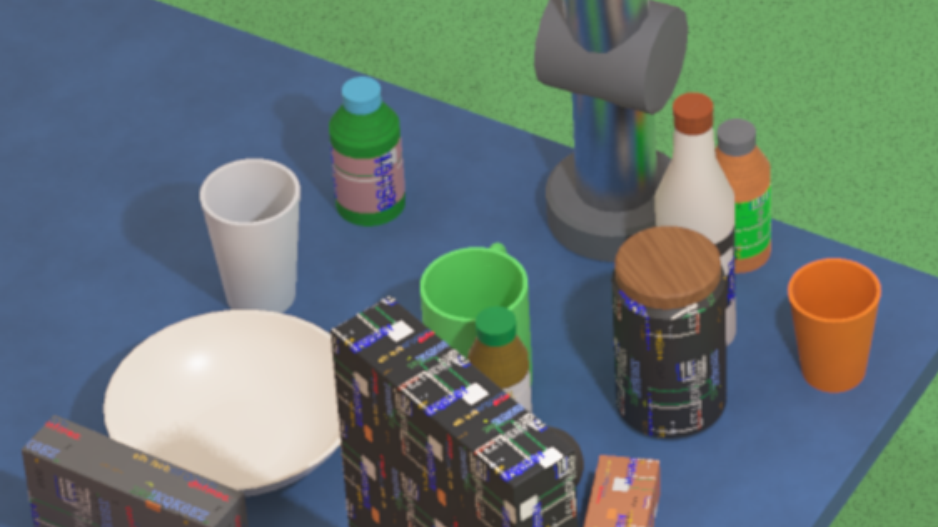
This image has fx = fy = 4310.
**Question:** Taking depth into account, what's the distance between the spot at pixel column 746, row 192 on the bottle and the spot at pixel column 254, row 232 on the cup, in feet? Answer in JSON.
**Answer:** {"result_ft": 1.2}

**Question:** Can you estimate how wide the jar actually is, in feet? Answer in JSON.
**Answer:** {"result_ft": 0.3}

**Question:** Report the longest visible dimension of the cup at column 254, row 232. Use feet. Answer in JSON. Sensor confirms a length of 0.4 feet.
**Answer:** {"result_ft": 0.4}

